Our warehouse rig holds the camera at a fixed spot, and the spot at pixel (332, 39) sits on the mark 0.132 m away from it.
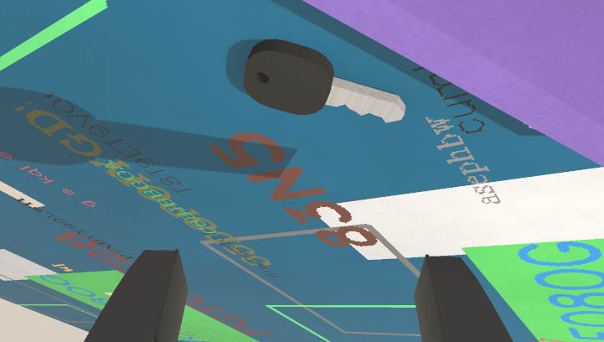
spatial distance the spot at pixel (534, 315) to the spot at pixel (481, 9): 0.246 m
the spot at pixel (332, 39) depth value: 0.132 m
